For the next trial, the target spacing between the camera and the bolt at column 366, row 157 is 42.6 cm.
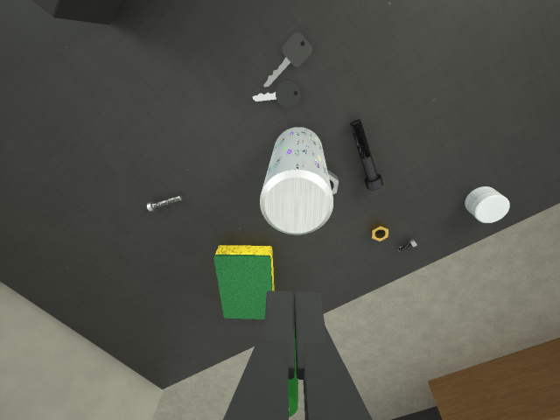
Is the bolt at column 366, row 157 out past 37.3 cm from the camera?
no
